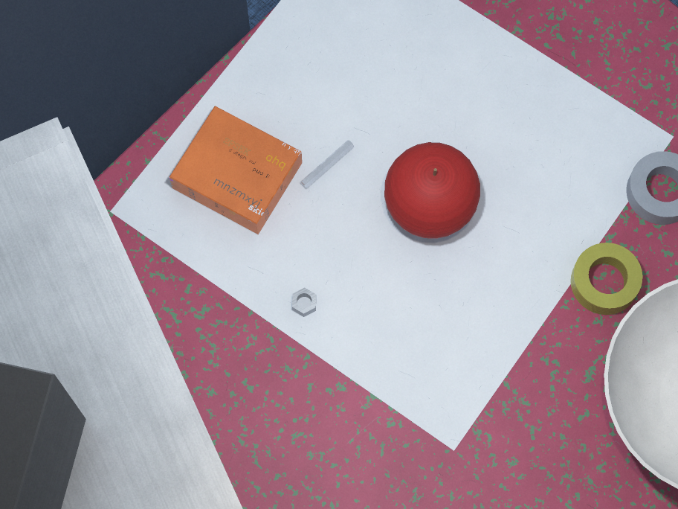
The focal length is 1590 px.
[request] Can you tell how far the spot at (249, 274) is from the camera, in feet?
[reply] 4.3
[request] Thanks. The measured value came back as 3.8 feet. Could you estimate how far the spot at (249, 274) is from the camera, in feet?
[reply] 3.8
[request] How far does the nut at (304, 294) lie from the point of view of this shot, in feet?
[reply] 3.8
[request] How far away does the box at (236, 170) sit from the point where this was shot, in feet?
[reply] 3.8
